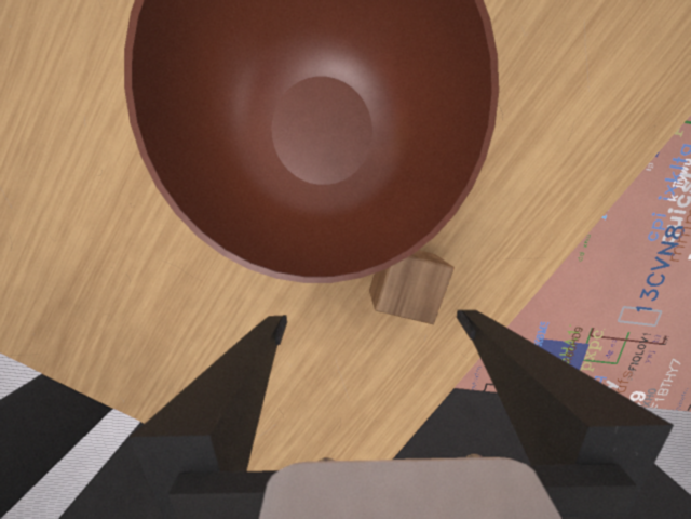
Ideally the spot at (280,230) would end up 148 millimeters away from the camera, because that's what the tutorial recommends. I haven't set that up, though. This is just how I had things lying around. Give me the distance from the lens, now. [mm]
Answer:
164 mm
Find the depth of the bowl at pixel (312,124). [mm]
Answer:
172 mm
